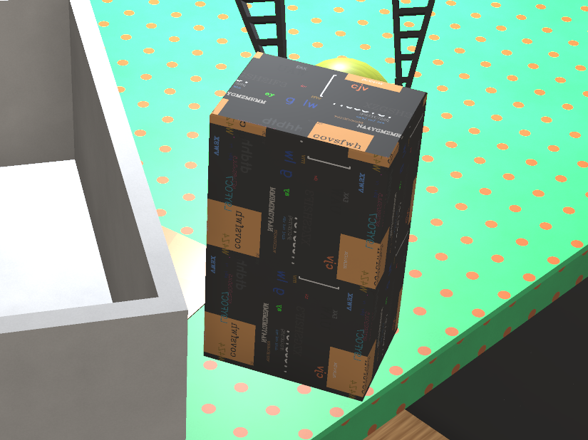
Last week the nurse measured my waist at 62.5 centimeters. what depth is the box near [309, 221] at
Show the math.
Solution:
Real size ~ 17.0 cm
Opposite edges: (283, 378), (323, 67)
Size in the image = sqrt((323 - 283)**2 + (378 - 67)**2) = 314 px
Focal length ~ 1600 px
Distance from the camera = focal length * real size / size in the image = 1600 * 17.0 / 314 = 86.6 cm
